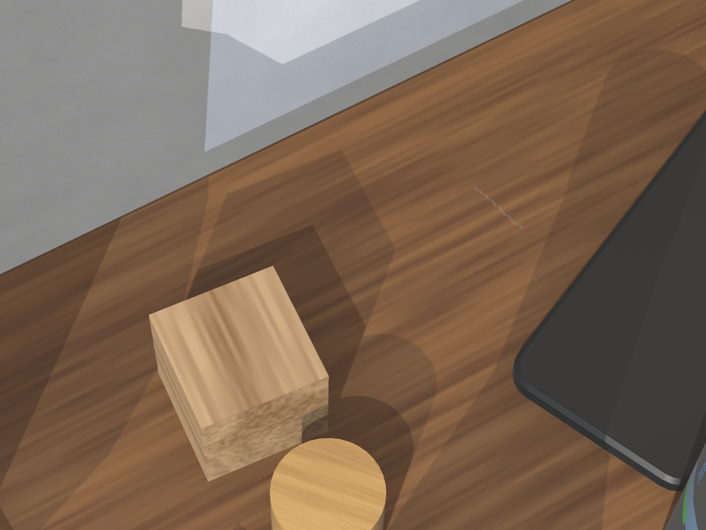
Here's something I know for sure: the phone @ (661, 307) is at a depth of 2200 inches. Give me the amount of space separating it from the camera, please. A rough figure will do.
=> That 2200 inches doesn't fit this picture. I'd estimate 23 inches.
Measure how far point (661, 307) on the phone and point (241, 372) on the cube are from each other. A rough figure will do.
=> 6 inches
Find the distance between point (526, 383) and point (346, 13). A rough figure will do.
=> 7 inches
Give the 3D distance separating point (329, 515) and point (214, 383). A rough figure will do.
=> 2 inches
